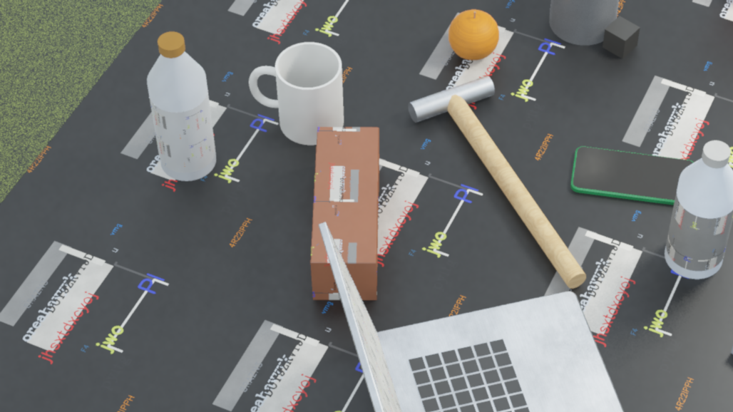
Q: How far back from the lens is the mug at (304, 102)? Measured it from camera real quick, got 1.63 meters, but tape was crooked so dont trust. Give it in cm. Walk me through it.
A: Actual size ≈ 9.3 cm
Edge pixels: (279, 111), (341, 69)
Apparent size = √((341 - 279)² + (111 - 69)²) = 75 px
Focal length ≈ 1690 px
Distance = focal length · actual size / apparent size = 1690 · 9.3 / 75 = 209.6 cm
